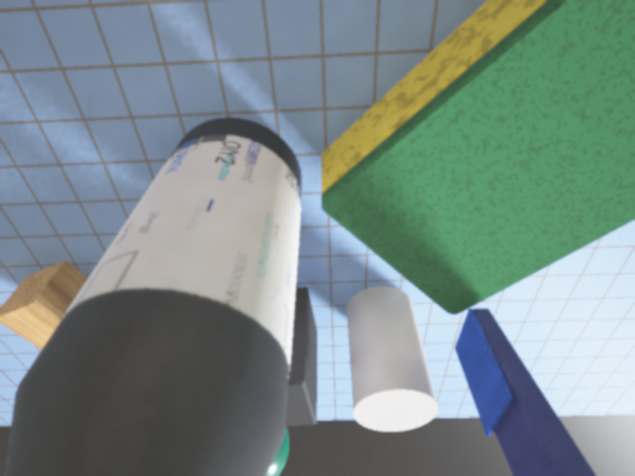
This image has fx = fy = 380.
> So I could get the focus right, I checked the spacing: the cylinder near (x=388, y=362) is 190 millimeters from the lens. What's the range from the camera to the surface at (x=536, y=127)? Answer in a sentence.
Measured from the camera, the surface at (x=536, y=127) is 124 millimeters away.
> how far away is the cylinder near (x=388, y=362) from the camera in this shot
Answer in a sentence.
Along the camera's viewing axis, the cylinder near (x=388, y=362) is 190 millimeters out.
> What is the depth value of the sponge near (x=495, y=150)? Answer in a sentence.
Measured from the camera, the sponge near (x=495, y=150) is 129 millimeters away.
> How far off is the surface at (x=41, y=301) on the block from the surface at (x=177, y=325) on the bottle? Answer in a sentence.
The direct distance between the surface at (x=177, y=325) on the bottle and the surface at (x=41, y=301) on the block works out to 162 millimeters.
